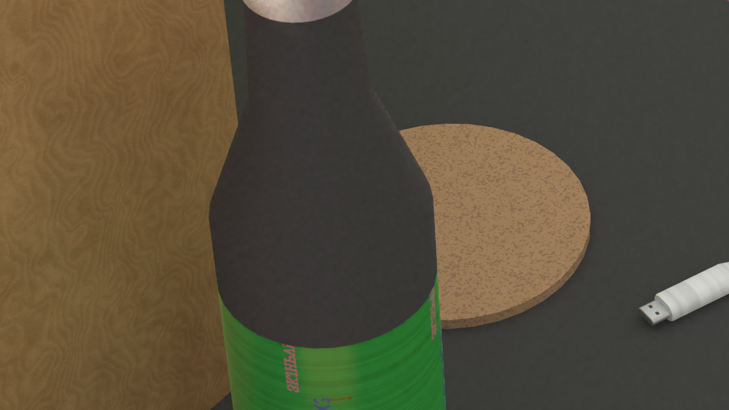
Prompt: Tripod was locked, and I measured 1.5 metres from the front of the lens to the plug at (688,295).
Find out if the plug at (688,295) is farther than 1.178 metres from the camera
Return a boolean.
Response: True

